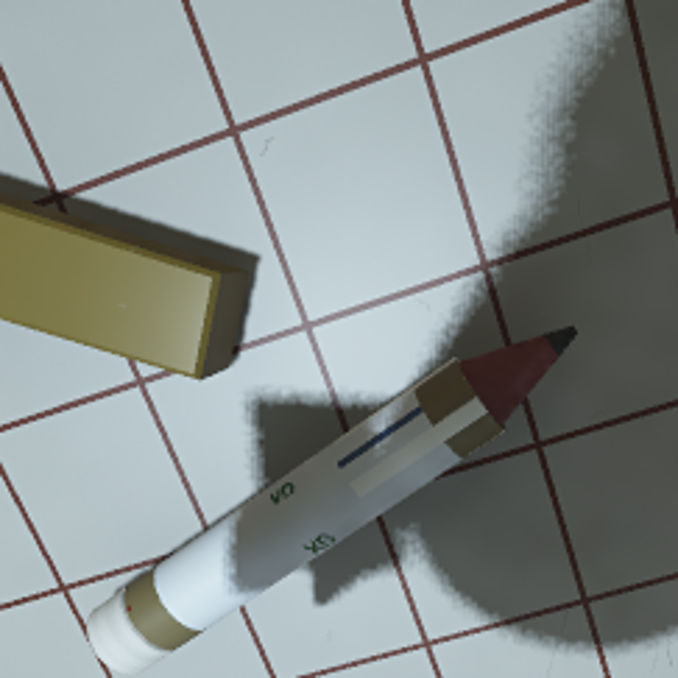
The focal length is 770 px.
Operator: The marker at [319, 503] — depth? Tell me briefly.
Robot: 0.162 m from the camera.
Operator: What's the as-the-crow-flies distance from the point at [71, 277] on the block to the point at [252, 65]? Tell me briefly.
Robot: That's roughly 0.056 m.
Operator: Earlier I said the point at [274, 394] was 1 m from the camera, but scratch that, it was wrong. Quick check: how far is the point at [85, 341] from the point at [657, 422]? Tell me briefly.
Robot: Roughly 0.121 m.
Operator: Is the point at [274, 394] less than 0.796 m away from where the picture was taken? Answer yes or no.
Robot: Yes
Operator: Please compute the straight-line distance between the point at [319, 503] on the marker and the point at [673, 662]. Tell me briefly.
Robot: approx 0.097 m
